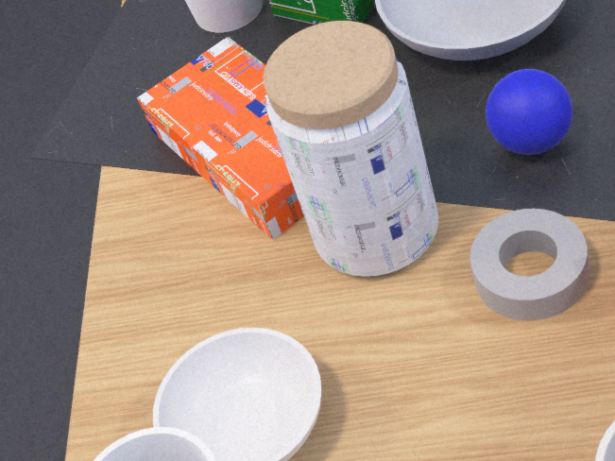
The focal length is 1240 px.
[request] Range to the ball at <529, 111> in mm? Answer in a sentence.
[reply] The distance between the lens and the ball at <529, 111> is 712 mm.
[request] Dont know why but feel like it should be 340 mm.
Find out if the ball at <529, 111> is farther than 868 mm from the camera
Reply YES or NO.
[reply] NO
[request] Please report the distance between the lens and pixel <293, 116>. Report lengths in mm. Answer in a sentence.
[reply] Seen from the camera, pixel <293, 116> lies at a depth of 626 mm.
